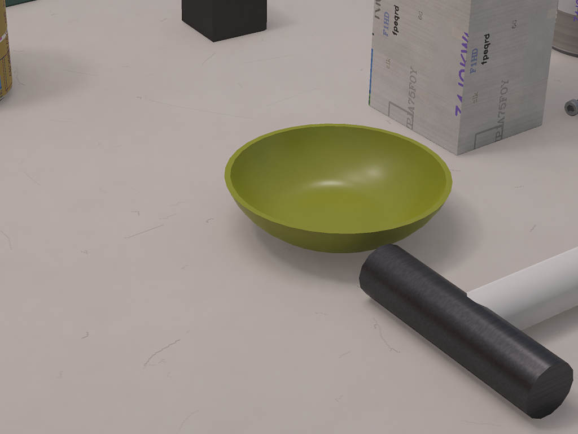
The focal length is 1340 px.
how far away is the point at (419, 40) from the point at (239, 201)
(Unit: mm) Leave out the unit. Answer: 168
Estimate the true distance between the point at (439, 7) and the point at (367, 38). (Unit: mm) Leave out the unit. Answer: 171
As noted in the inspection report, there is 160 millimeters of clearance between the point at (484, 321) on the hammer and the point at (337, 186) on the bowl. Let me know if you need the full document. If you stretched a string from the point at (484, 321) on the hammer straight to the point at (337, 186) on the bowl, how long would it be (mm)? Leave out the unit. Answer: 160
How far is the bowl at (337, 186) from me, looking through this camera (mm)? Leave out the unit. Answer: 688
